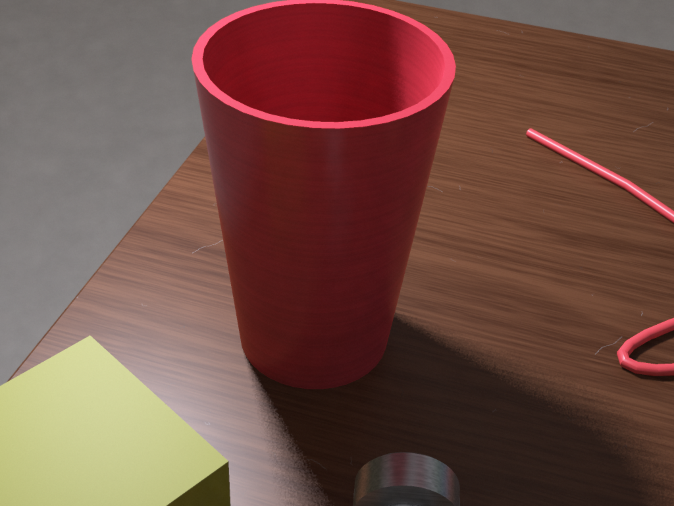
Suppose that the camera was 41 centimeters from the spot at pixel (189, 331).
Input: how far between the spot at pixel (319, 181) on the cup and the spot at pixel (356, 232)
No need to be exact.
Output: 3 centimeters
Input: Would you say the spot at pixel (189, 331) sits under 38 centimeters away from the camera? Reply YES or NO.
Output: NO
